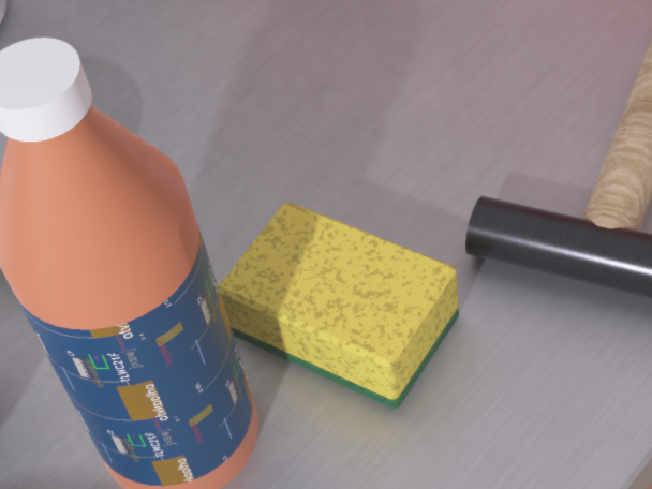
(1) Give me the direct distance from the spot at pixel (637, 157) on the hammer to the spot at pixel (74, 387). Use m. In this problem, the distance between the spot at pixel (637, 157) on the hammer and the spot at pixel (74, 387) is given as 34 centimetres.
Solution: A string stretched from the spot at pixel (637, 157) on the hammer to the spot at pixel (74, 387) would measure 0.34 meters.
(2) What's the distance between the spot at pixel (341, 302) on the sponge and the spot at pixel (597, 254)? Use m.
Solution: As the crow flies, the spot at pixel (341, 302) on the sponge to the spot at pixel (597, 254) is 0.14 meters.
